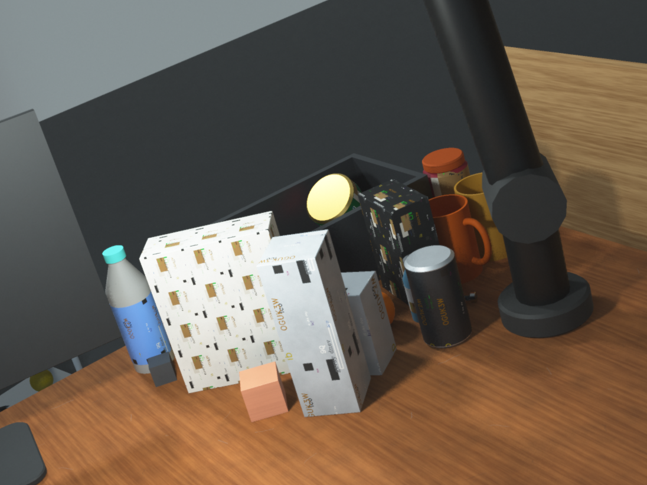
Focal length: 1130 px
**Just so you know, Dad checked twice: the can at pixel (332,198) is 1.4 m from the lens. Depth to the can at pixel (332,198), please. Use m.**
1.4 m

